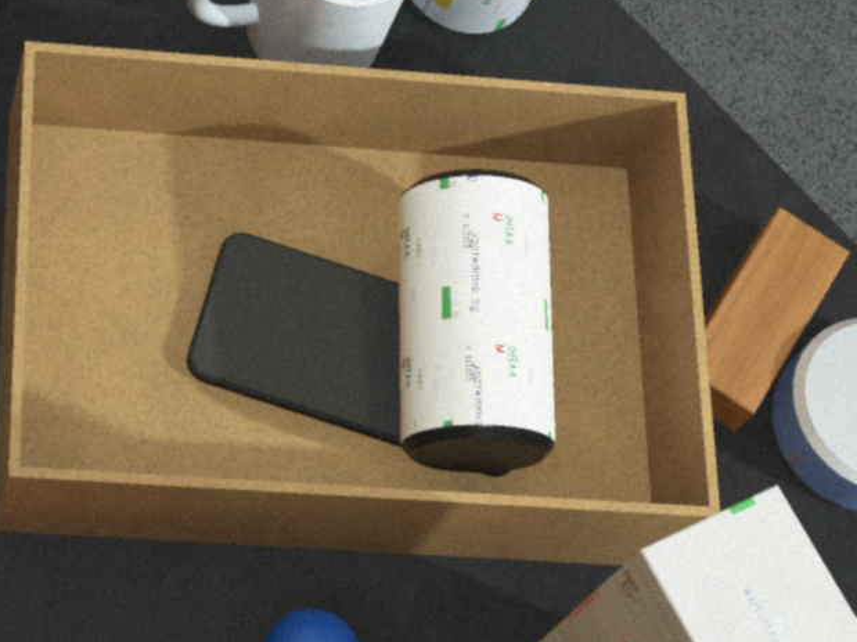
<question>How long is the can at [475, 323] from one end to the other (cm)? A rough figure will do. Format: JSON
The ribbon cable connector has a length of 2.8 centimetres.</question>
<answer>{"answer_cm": 13}</answer>
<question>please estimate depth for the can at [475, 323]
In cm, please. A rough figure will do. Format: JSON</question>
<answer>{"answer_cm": 108}</answer>
